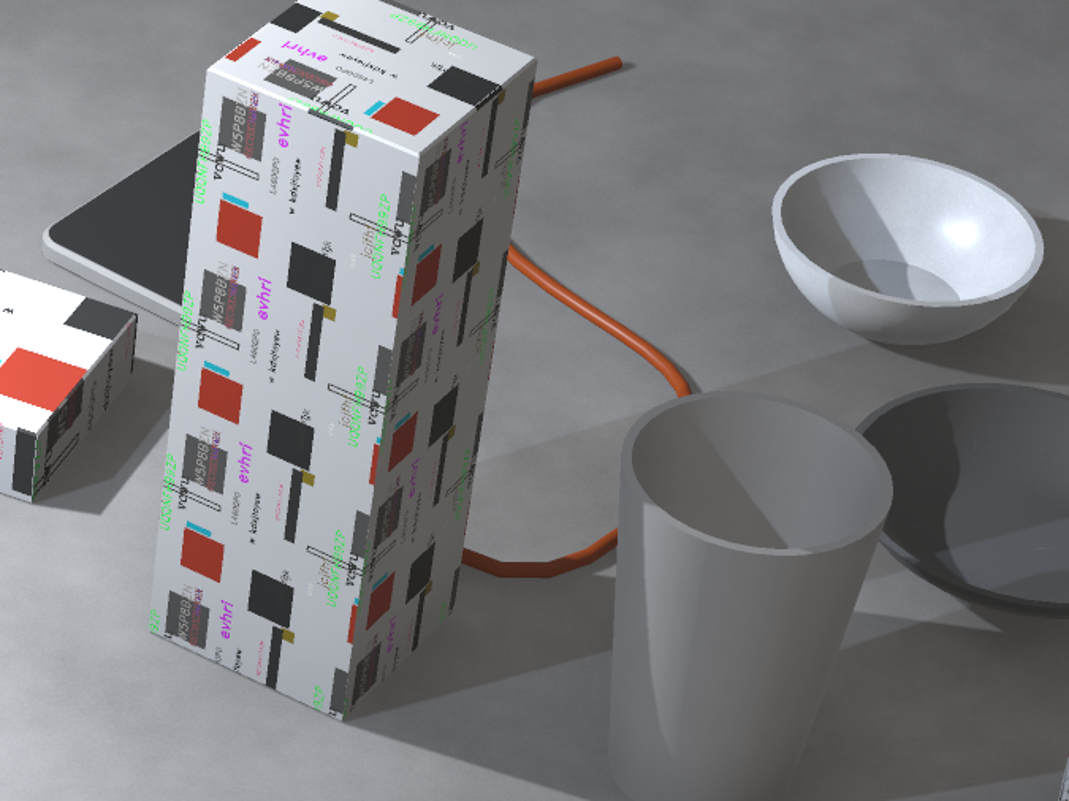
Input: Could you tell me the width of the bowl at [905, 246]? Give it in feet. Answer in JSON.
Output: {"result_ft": 0.3}
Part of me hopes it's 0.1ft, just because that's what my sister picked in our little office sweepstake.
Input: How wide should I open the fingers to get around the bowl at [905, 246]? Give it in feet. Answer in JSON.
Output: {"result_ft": 0.3}
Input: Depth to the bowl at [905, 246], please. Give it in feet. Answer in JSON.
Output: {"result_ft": 5.5}
